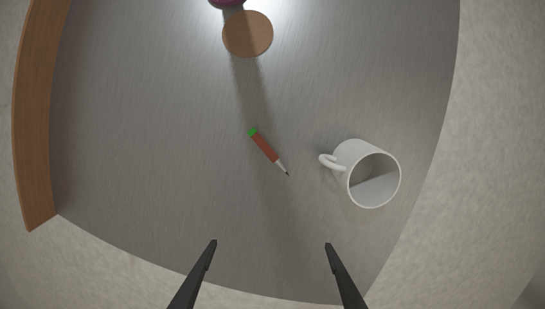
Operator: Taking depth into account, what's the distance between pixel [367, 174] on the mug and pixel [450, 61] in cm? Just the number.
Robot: 32.2
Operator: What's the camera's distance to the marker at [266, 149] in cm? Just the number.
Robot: 40.2
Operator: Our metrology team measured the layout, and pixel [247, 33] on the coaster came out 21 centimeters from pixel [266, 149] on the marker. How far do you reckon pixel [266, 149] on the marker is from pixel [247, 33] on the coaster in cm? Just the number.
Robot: 21
